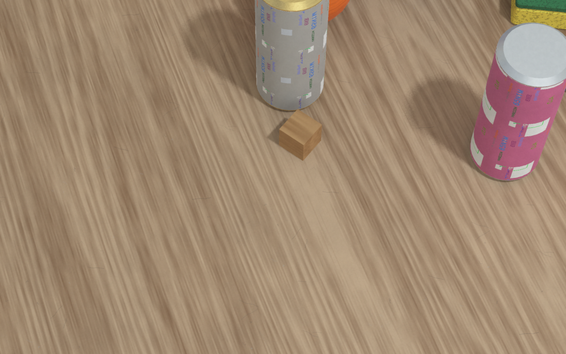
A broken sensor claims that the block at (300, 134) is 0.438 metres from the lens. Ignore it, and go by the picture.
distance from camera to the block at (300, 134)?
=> About 0.909 metres.
